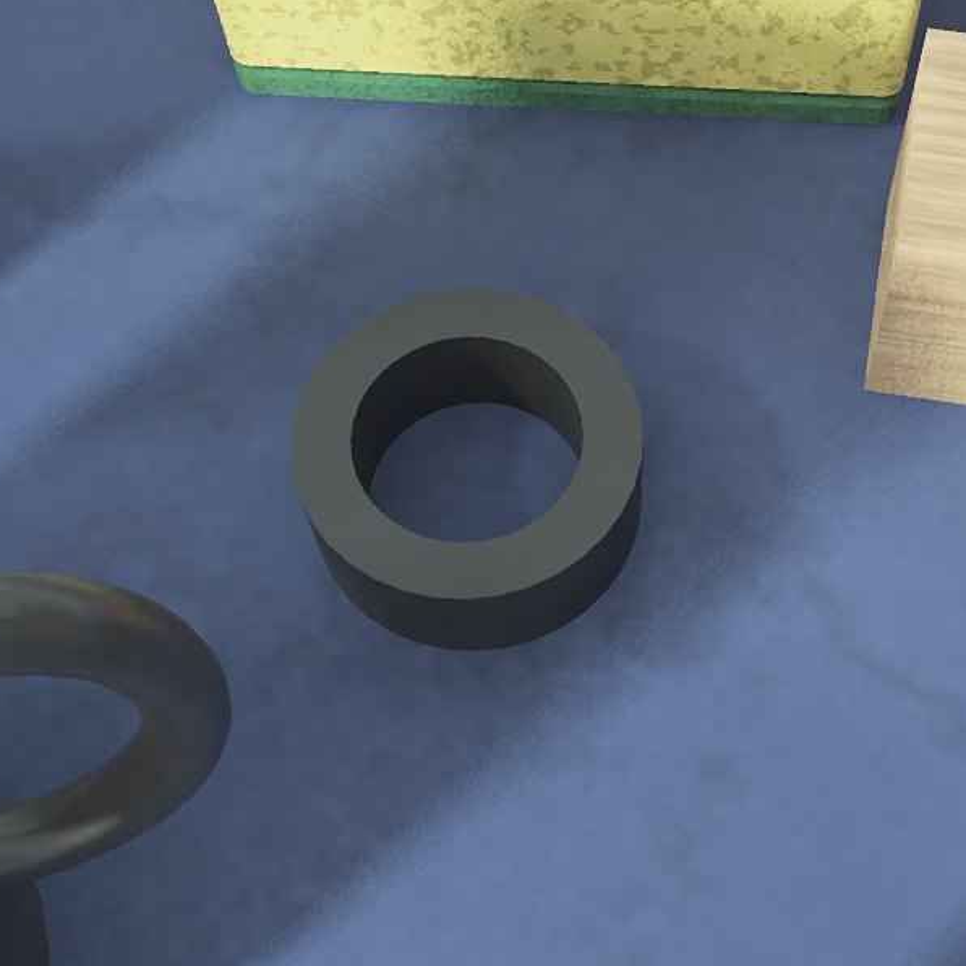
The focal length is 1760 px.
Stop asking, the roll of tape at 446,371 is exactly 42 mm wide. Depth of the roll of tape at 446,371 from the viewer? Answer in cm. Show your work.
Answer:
Real span ~ 4.2 cm, as given
Endpoints: (309, 522), (639, 413)
Span in the image = sqrt((639 - 309)**2 + (522 - 413)**2) = 348 px
Depth = focal length * real span / span in the image = 1760 * 4.2 / 348 = 21.2 cm
